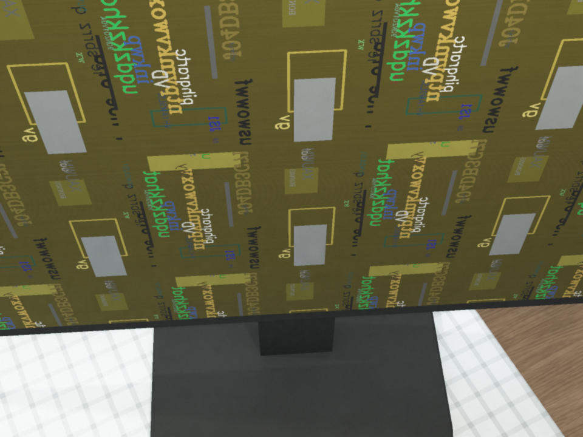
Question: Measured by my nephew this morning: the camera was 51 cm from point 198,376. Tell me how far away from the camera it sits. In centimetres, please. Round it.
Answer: 51

